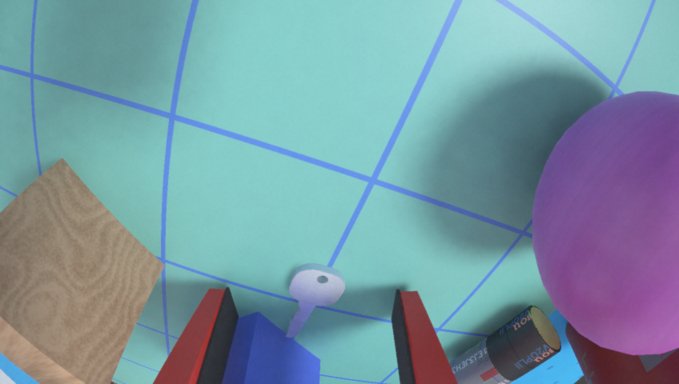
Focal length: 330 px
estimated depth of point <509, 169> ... 9 cm
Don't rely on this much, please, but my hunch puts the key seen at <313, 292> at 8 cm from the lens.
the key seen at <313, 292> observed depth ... 11 cm
